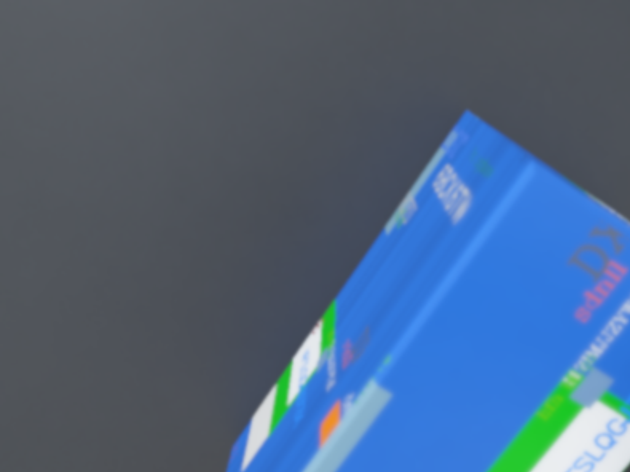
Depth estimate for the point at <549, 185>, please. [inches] 3.1
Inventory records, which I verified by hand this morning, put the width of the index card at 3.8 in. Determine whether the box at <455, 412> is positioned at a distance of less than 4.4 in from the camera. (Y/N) Y
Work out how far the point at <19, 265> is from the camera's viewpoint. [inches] 5.2
